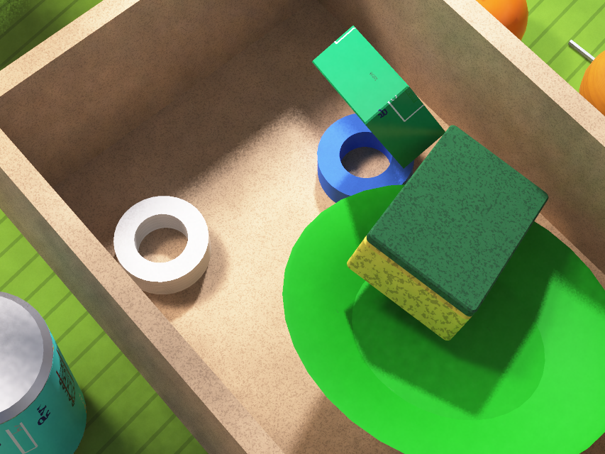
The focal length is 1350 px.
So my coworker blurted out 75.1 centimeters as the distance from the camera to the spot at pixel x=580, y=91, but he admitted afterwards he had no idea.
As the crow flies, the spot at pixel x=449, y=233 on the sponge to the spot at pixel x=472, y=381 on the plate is 7.8 centimeters.
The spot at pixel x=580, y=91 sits 82.3 centimeters from the camera.
